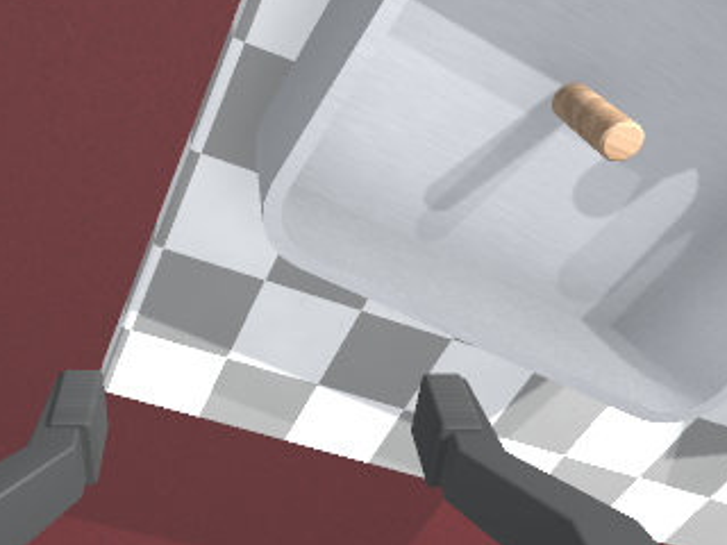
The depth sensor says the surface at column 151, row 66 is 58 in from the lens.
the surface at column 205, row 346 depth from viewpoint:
19.8 in
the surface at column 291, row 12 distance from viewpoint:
15.2 in
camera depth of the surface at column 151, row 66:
58 in
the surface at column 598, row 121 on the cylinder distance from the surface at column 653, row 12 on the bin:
3.1 in
